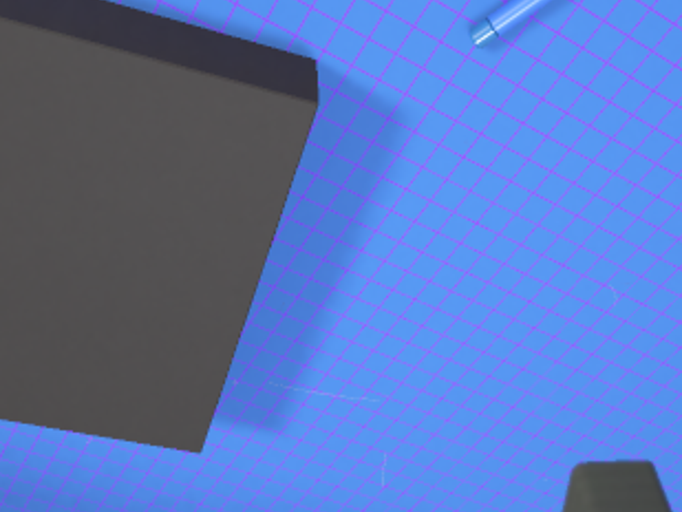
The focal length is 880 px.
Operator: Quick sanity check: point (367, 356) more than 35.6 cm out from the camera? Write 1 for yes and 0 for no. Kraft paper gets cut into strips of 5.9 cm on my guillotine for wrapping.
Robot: 1.
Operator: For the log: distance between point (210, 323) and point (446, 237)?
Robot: 11.1 cm.
